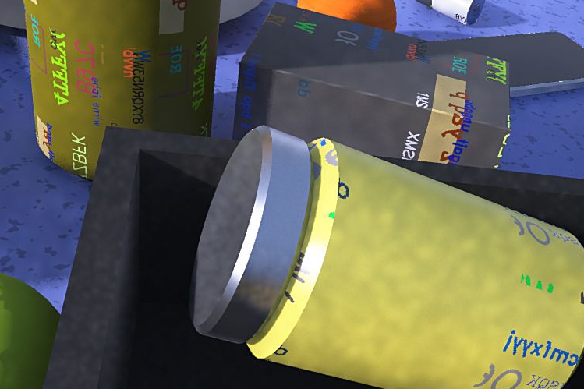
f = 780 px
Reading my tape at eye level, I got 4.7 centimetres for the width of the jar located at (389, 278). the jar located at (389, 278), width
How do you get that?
Actual span = 4.7 cm (your figure)
Answer: 4.7 cm
